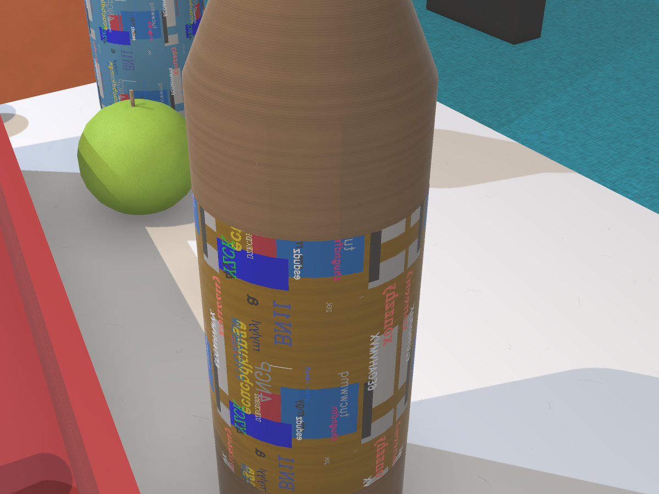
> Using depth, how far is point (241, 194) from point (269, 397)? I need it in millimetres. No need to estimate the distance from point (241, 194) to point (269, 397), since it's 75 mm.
75 millimetres
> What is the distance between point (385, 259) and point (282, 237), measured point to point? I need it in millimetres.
It comes to 33 millimetres.
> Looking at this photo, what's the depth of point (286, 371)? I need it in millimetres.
It's 267 millimetres away.
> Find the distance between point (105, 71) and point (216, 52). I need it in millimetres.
Straight line: 344 millimetres.
